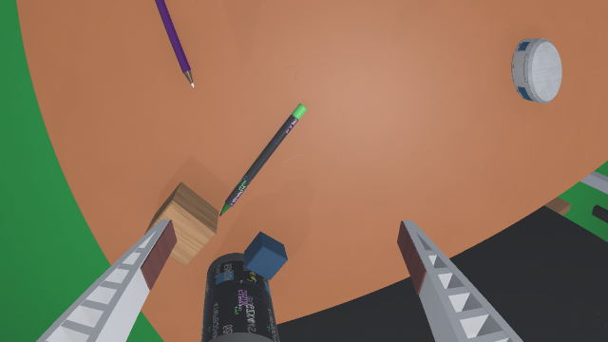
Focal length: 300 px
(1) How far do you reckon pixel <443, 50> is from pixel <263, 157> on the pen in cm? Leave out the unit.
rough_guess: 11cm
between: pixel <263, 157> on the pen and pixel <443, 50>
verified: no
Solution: 22
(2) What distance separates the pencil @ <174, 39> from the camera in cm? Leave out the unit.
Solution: 22.8
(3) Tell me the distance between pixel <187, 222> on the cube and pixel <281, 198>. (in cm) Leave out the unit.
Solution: 9.9
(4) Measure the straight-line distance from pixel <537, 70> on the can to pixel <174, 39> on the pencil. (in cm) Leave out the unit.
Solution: 39.8
